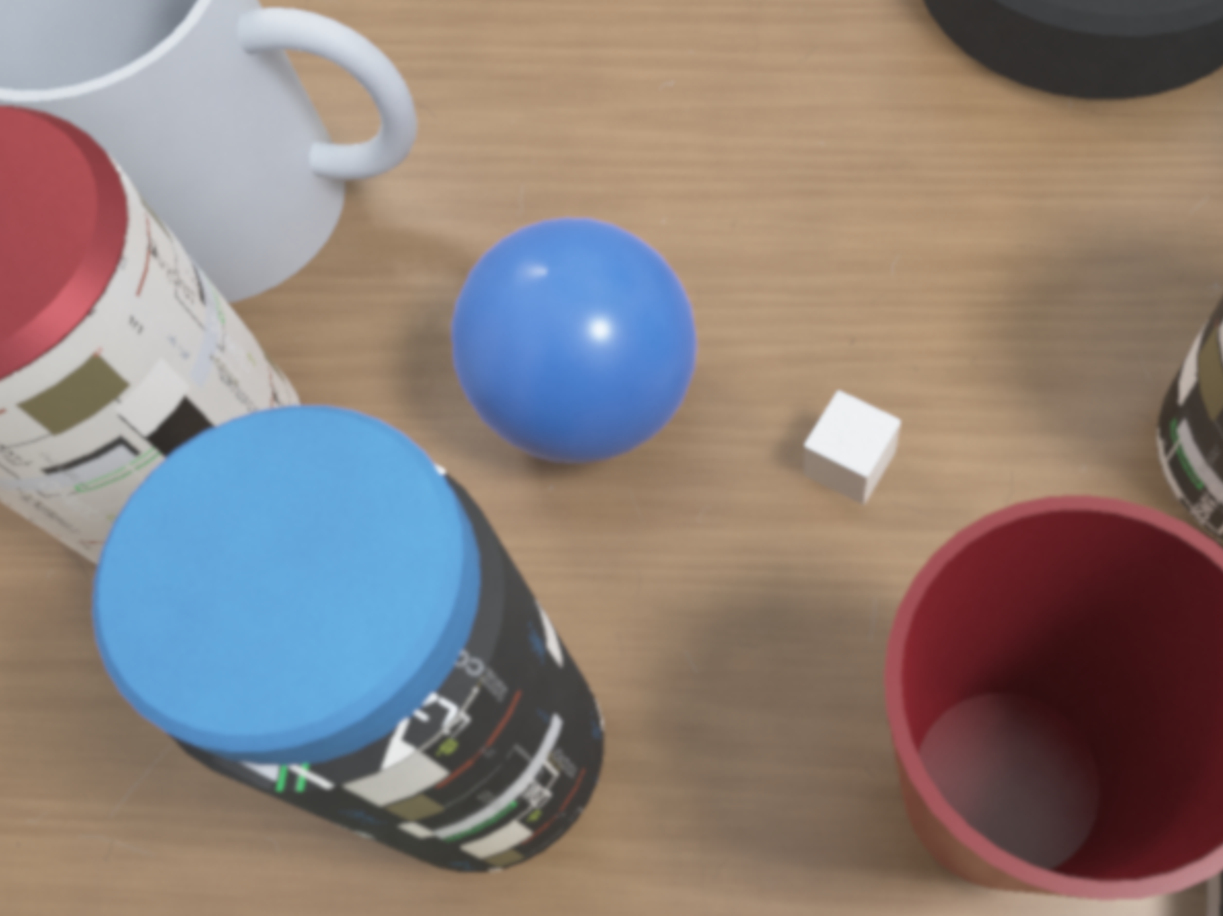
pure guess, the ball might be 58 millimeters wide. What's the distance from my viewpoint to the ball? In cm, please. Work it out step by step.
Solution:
Physical size ~ 6.1 cm
Opposite edges: (453, 340), (694, 340)
Apparent size = 694 - 453 = 241 px
Focal length ~ 1200 px
Depth = focal length * physical size / apparent size = 1200 * 6.1 / 241 = 30.4 cm
